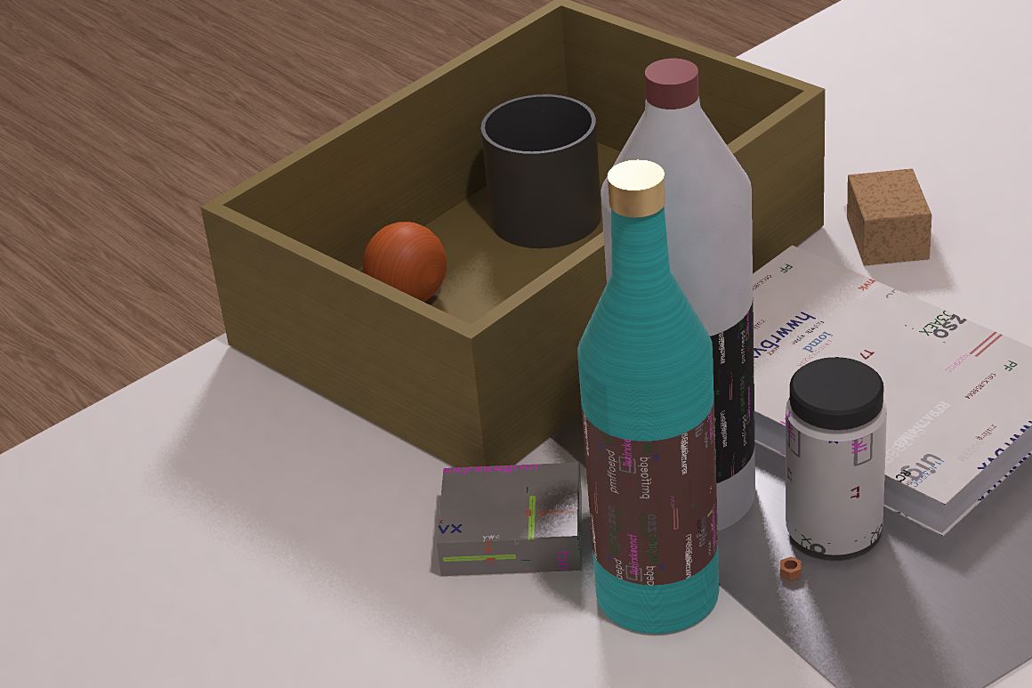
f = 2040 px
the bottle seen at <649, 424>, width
about 7.4 cm
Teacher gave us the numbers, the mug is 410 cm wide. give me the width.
About 8.5 cm, going by the photo. Is 410 cm a typo?
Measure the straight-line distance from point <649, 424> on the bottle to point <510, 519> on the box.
about 18 cm
